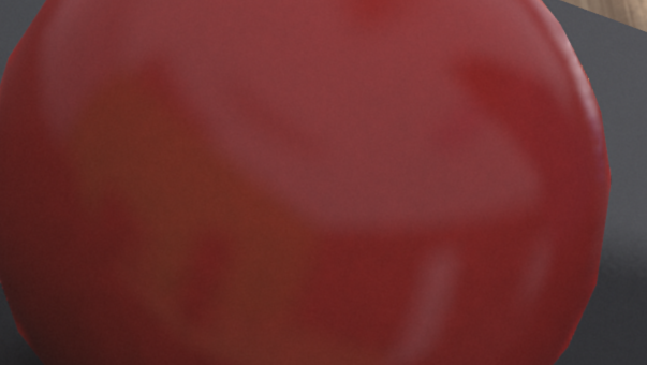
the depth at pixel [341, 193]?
24.3 centimeters

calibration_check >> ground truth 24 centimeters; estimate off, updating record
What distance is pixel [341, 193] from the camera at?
24 centimeters

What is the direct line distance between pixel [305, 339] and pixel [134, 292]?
1.8 centimeters

